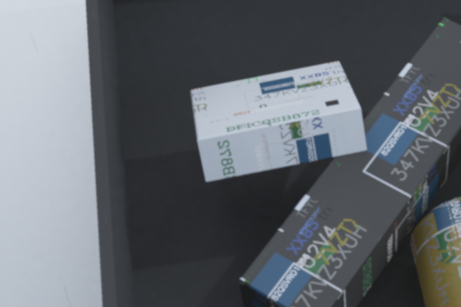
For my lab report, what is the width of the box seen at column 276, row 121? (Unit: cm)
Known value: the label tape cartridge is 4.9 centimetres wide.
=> Width-wise, the box seen at column 276, row 121 comes in at 8.3 centimetres.
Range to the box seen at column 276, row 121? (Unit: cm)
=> In camera coordinates, the box seen at column 276, row 121 has a depth of 62 centimetres.
